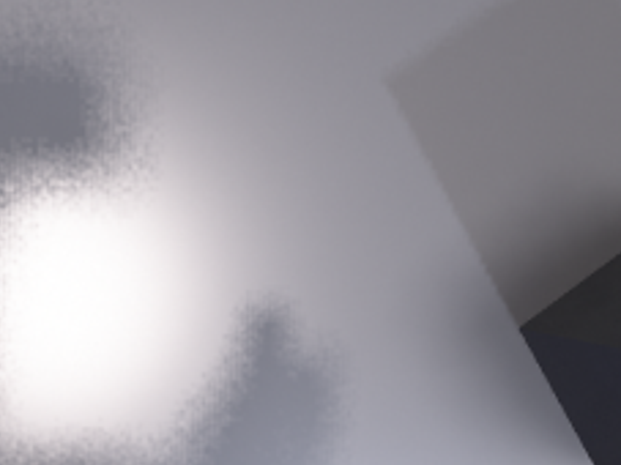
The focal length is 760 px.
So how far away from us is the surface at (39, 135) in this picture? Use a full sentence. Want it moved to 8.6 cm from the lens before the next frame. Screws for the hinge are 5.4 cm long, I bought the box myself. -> The distance from the camera to the surface at (39, 135) is 18.7 cm.
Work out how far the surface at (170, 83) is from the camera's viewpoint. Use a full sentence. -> The camera sees the surface at (170, 83) at a depth of 19.8 cm.
